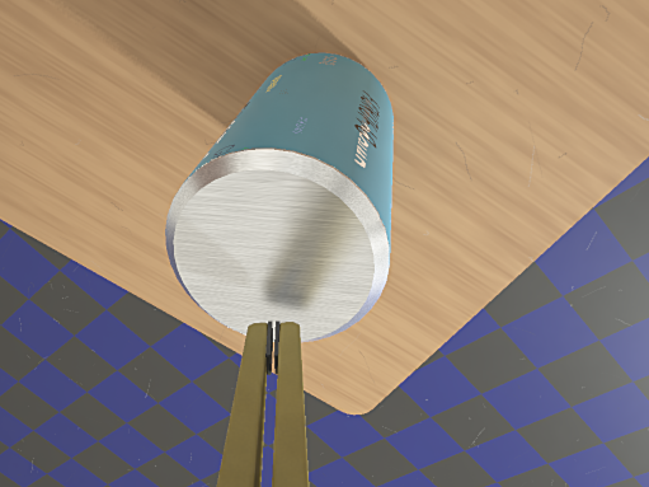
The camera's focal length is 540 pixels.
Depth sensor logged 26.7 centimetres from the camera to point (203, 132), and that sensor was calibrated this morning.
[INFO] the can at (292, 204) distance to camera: 14.3 centimetres
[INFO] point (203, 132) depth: 26.7 centimetres
